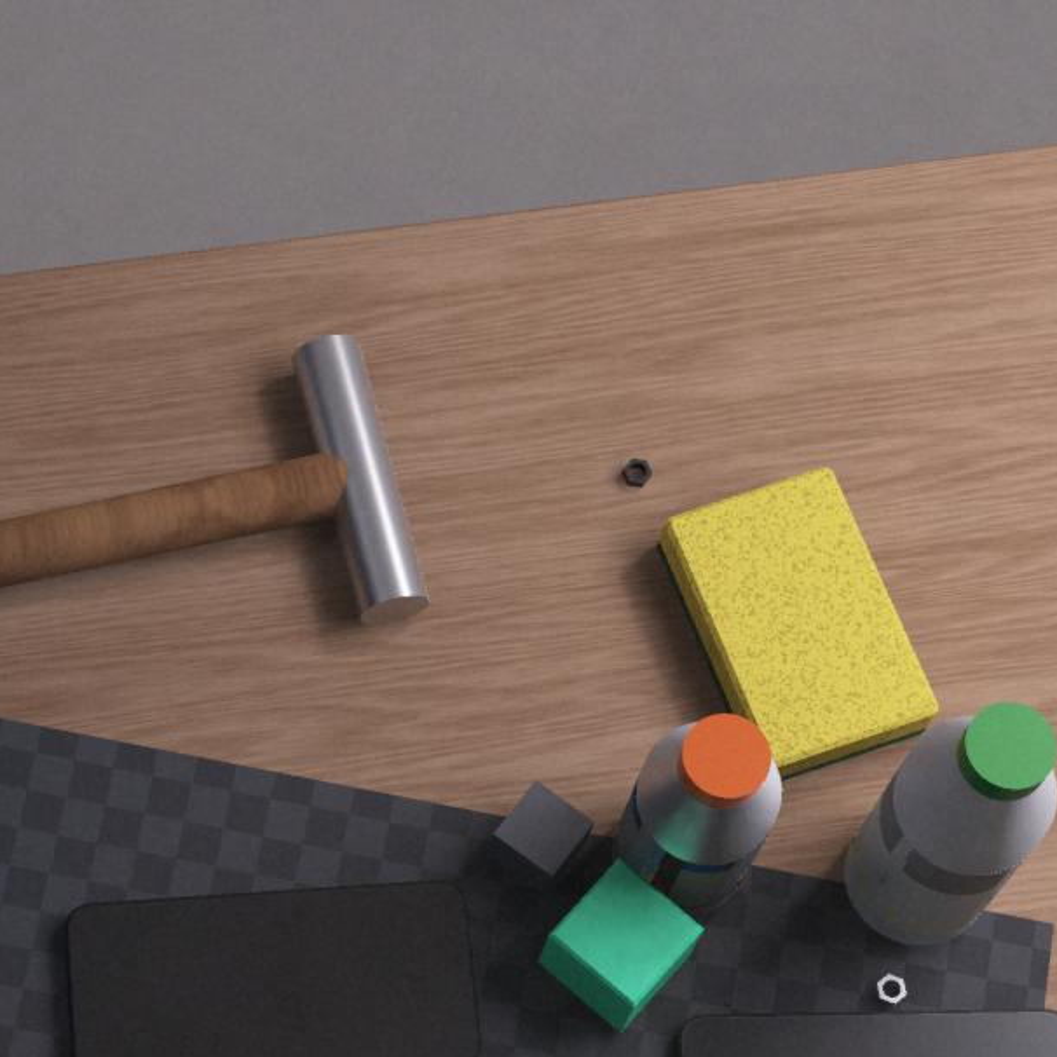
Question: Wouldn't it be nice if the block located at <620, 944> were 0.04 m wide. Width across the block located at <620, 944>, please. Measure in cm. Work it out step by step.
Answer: Depth ≈ 120.8 cm
Opposite edges: (575, 906), (664, 982)
Size in the image = sqrt((664 - 575)^2 + (982 - 906)^2) = 117 px
Focal length ≈ 3410 px
True size = depth * size in the image / focal length = 120.8 * 117 / 3410 = 4.1 cm
